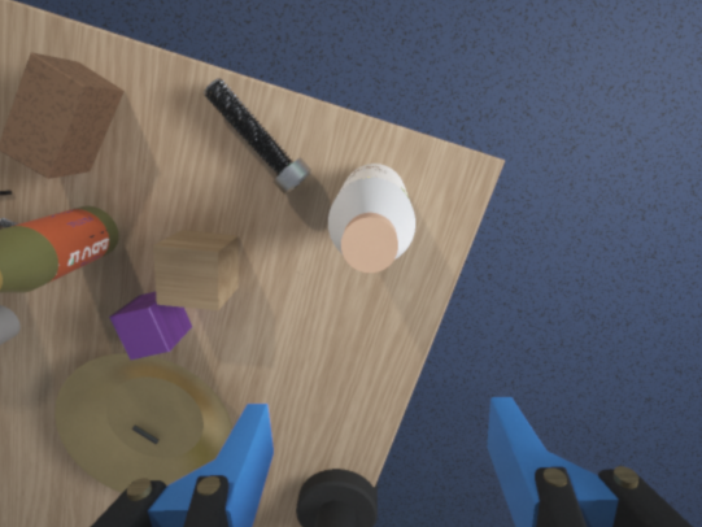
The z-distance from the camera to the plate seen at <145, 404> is 0.449 m.
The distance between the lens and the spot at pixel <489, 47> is 0.984 m.
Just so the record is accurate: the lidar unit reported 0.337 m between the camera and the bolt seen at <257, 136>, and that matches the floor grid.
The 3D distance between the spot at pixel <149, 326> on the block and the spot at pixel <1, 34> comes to 0.258 m.
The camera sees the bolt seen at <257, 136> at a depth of 0.337 m.
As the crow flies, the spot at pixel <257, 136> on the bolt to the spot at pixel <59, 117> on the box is 0.139 m.
